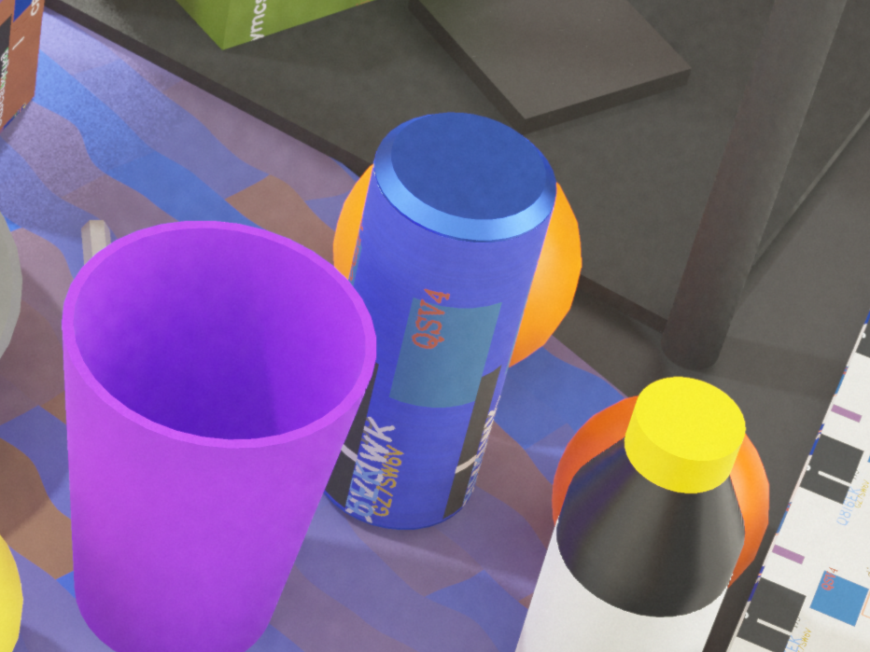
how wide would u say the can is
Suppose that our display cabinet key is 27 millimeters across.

Just about 46 millimeters.

